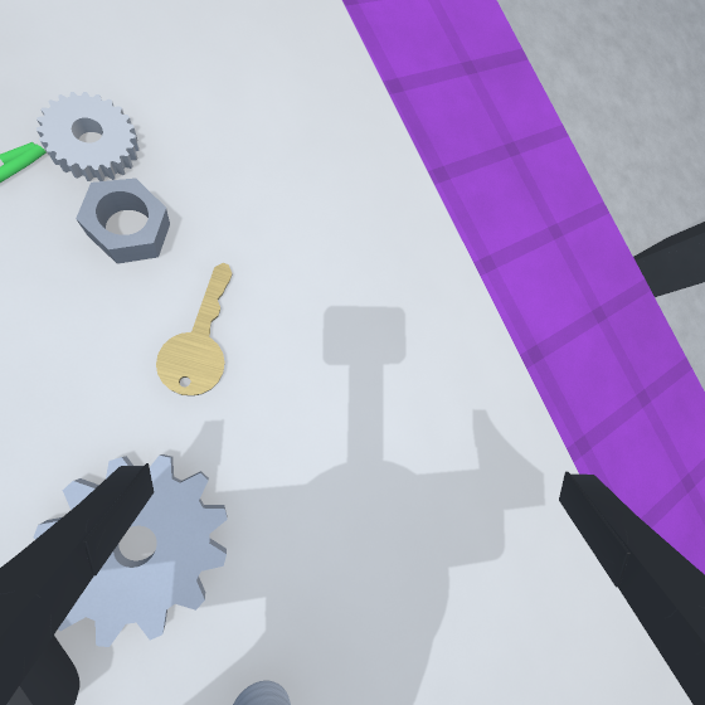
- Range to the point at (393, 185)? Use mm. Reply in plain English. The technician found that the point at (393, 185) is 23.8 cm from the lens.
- 238 millimeters, as you mentioned.
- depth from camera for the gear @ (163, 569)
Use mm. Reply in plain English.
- It's 162 millimeters away.
